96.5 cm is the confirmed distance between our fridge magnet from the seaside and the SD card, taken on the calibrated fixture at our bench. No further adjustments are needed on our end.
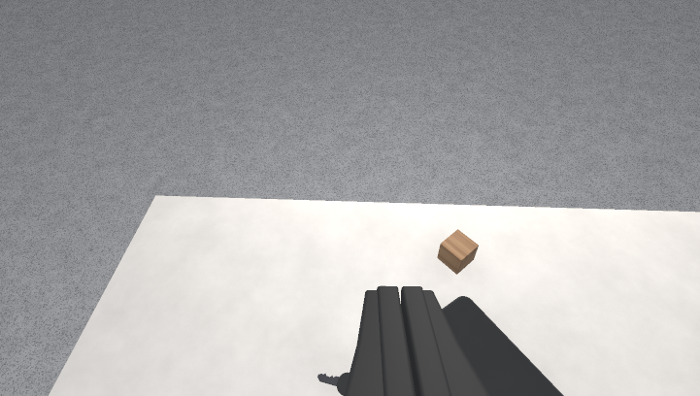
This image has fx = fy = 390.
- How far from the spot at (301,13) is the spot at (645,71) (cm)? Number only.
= 208.6
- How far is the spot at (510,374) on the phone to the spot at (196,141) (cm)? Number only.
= 176
